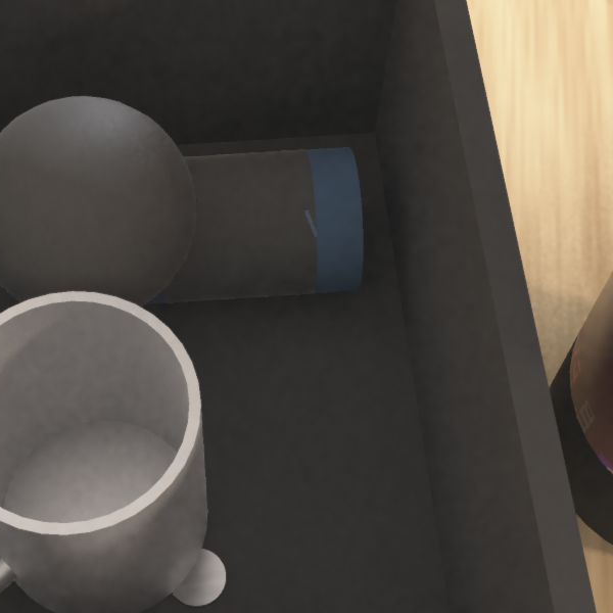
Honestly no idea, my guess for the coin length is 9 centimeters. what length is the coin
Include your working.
Depth ≈ 38.3 cm
Edge pixels: (188, 605), (220, 559)
Size in the image = sqrt((220 - 188)^2 + (605 - 559)^2) = 56 px
Focal length ≈ 1220 px
Physical size = depth * size in the image / focal length = 38.3 * 56 / 1220 = 1.8 cm
